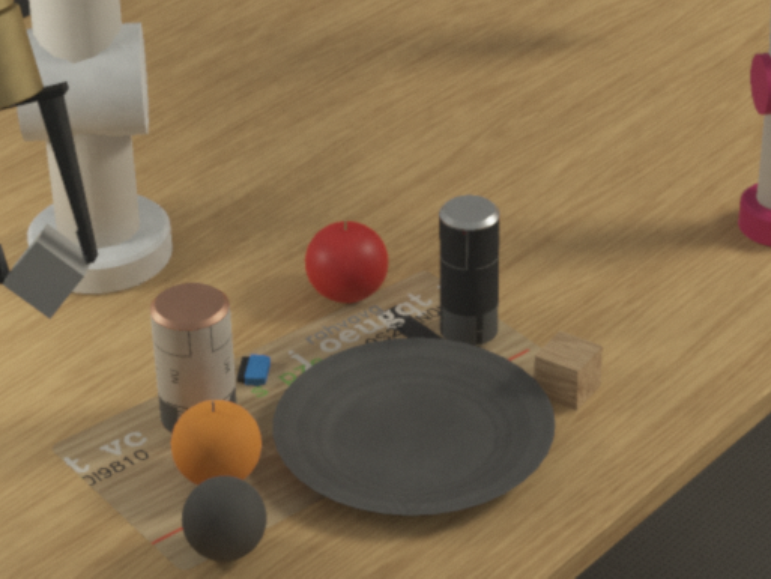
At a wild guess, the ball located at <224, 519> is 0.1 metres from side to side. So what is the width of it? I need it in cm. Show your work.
Distance ≈ 164.0 cm
Edges: (182, 518), (265, 518)
Apparent span = 265 - 182 = 83 px
Focal length ≈ 2110 px
True span = distance × apparent span / focal length = 164.0 × 83 / 2110 = 6.5 cm
